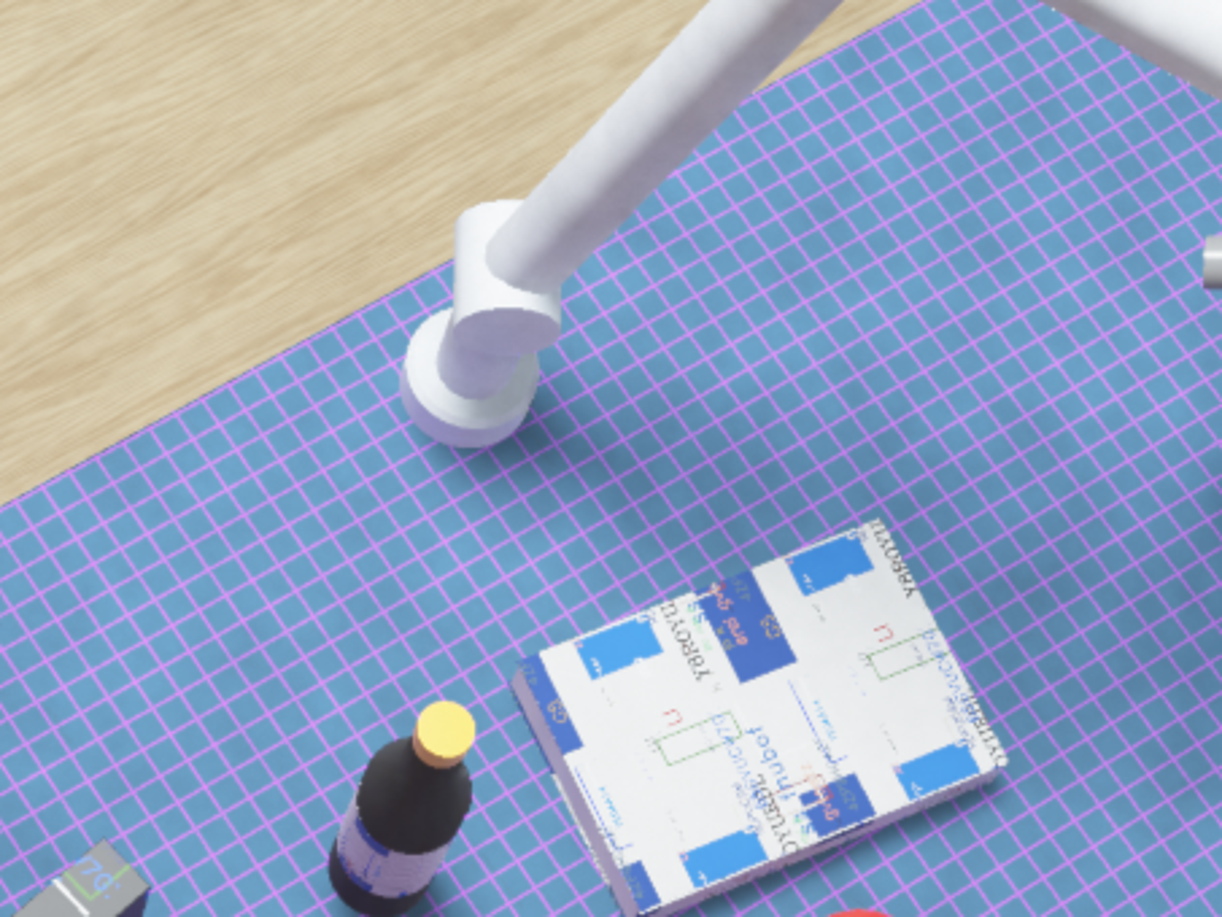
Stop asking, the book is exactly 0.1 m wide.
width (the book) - 0.1 m
